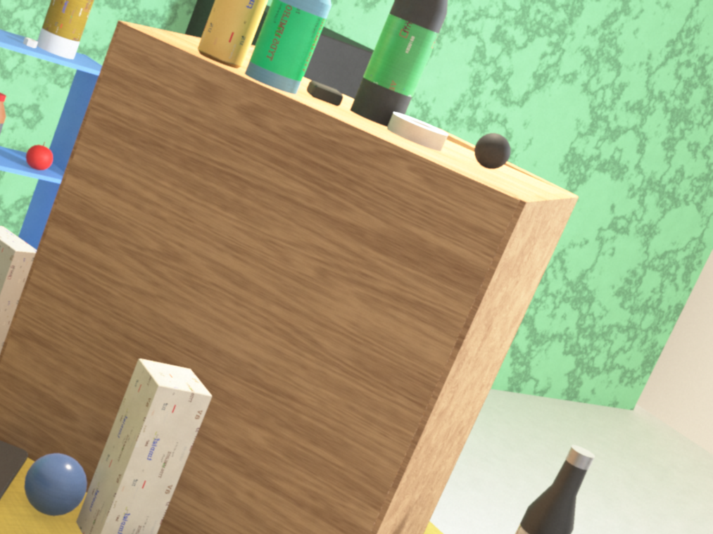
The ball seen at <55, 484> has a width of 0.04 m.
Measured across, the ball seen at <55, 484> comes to 0.04 m.
